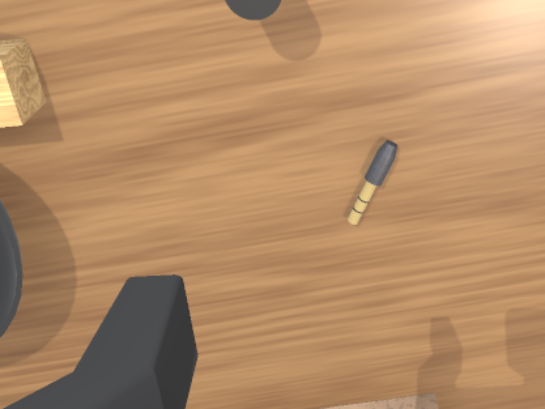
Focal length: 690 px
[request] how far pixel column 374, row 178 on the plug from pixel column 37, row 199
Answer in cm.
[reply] ~19 cm
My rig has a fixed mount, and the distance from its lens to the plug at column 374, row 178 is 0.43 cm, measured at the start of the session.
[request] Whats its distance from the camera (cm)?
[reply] About 39 cm, going by the photo. Is 0.43 cm a typo?
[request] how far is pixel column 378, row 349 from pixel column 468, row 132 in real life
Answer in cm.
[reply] Approximately 16 cm.
